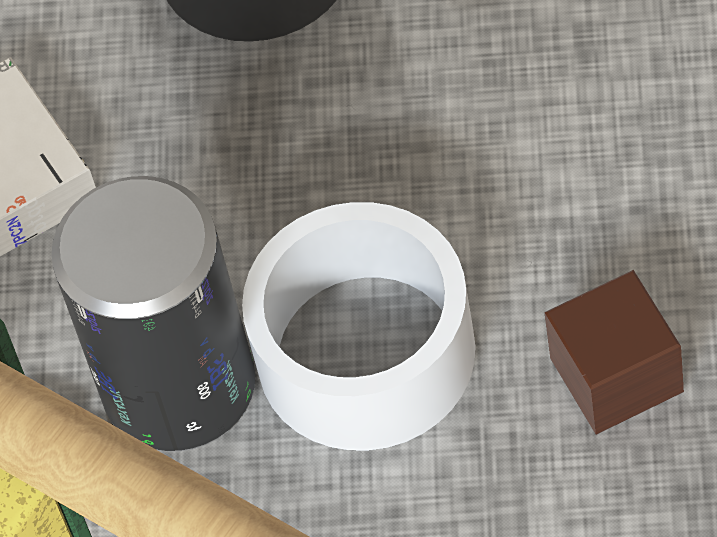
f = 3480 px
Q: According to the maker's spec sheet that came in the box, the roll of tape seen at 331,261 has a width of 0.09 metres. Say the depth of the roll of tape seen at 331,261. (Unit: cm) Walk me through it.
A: Actual size = 9.0 cm (given)
Edges: (250, 344), (469, 308)
Size in the image = sqrt((469 - 250)^2 + (344 - 308)^2) = 222 px
Depth = focal length * actual size / size in the image = 3480 * 9.0 / 222 = 141.1 cm
